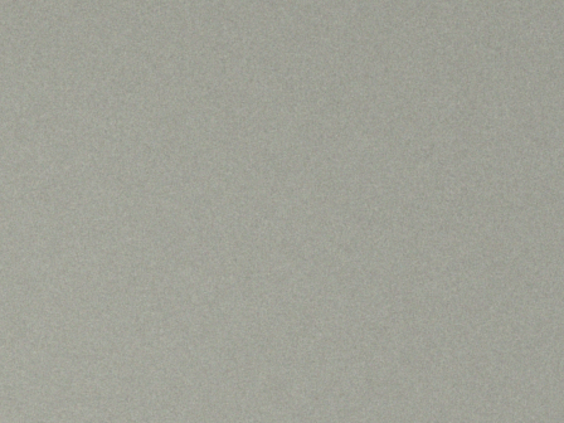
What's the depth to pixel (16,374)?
2.04 m
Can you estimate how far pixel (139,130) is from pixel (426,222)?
0.31 m
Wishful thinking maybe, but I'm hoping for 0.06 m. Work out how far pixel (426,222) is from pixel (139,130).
0.31 m
